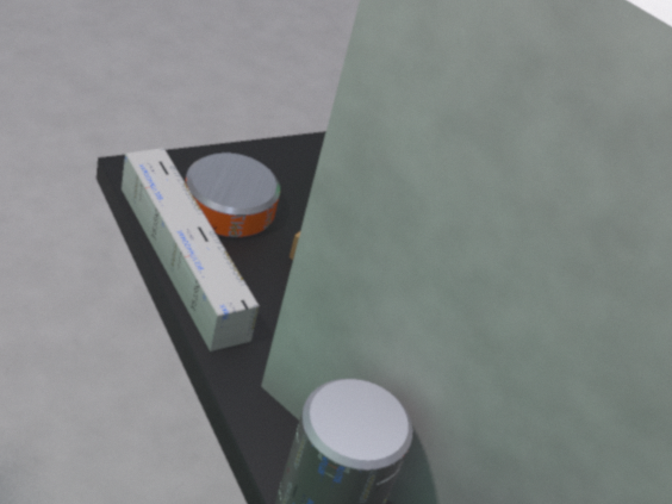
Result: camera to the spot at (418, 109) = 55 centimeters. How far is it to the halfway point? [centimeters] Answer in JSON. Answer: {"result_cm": 27.5}
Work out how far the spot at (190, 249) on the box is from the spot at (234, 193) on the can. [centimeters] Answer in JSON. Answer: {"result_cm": 8.5}
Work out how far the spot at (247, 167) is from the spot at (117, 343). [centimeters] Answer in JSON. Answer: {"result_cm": 79.3}
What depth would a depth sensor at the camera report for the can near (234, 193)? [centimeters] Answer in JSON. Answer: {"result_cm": 84.9}
